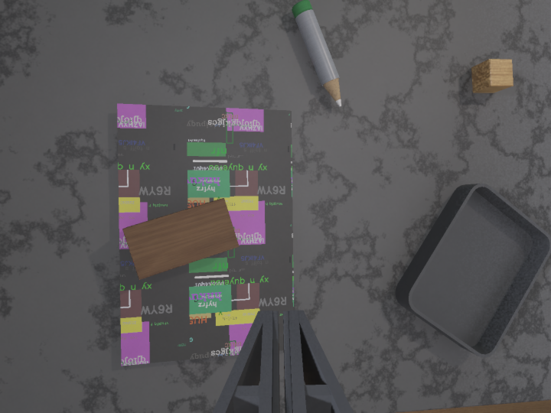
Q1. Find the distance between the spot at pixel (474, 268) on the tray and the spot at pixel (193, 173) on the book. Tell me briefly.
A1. roughly 263 millimetres

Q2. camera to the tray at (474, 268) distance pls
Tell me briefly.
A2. The depth is 360 millimetres.

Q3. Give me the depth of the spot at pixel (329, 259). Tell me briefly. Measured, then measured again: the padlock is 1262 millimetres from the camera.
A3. I'd say 332 millimetres.

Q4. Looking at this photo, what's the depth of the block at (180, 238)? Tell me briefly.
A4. Approximately 271 millimetres.

